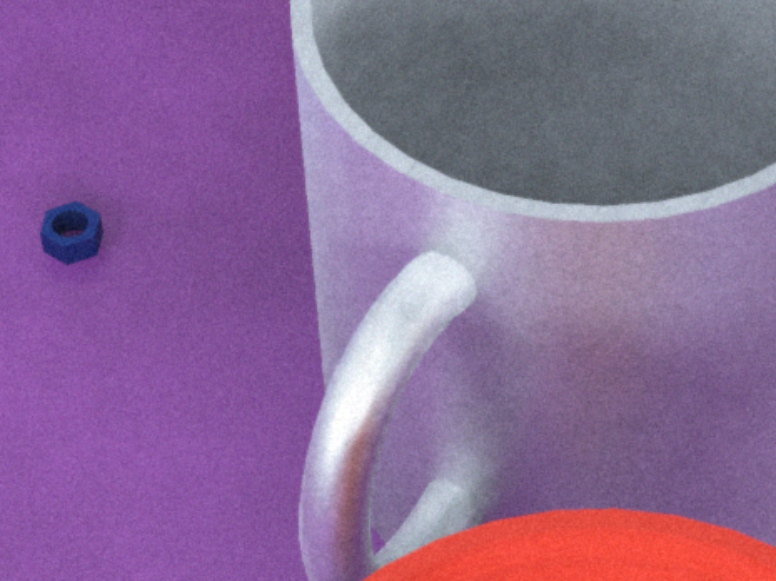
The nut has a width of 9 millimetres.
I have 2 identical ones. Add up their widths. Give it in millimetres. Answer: 18
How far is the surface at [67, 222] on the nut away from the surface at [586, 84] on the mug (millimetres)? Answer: 85
